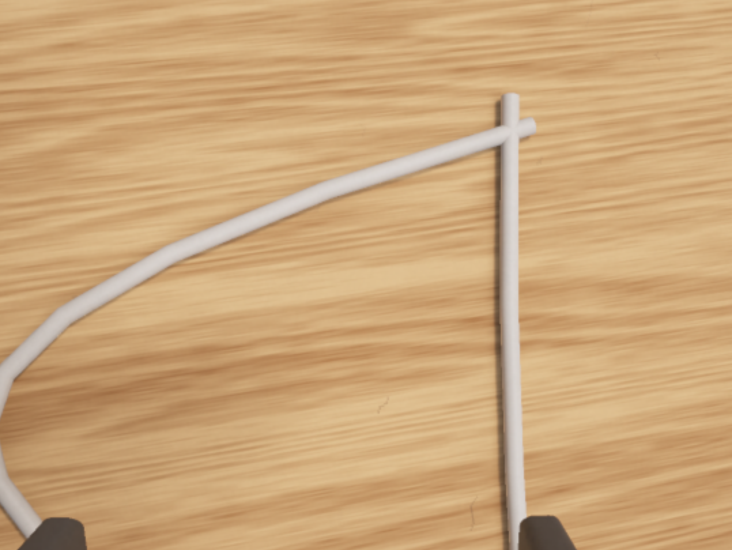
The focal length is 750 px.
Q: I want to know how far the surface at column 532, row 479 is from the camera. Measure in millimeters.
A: 195
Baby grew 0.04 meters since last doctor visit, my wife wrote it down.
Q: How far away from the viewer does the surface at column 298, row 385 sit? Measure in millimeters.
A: 189
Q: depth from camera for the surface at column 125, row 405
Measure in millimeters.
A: 183
